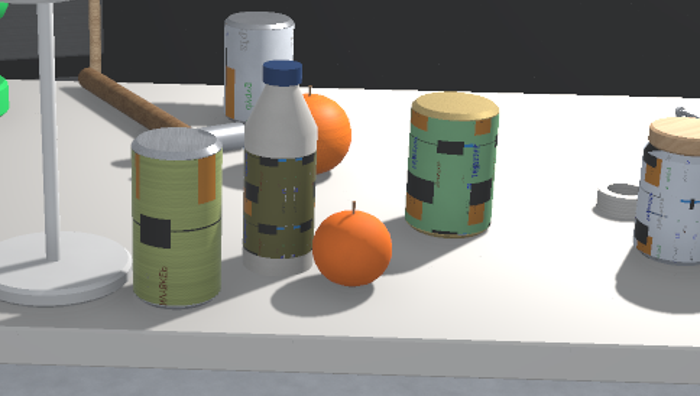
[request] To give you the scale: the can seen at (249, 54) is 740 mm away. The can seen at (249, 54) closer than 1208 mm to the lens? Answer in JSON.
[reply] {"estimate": true}
